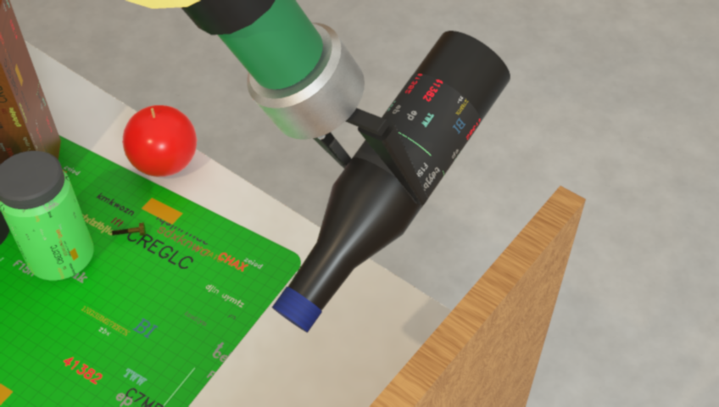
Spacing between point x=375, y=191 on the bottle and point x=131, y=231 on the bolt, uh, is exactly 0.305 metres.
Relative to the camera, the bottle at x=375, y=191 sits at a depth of 0.556 metres.
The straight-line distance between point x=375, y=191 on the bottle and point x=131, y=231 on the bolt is 0.305 metres.
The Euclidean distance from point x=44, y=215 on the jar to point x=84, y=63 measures 1.178 metres.
